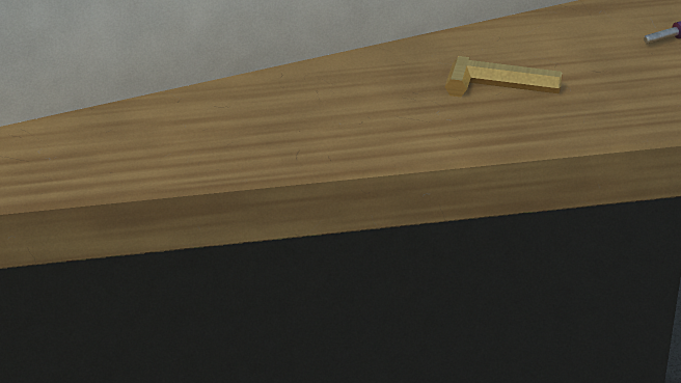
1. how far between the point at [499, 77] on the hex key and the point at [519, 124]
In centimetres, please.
About 3 centimeters.
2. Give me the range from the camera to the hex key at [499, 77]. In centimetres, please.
About 75.5 centimeters.
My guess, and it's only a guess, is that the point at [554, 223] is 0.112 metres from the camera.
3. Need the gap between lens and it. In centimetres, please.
About 162.9 centimeters.
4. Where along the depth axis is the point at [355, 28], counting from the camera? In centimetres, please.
About 77.9 centimeters.
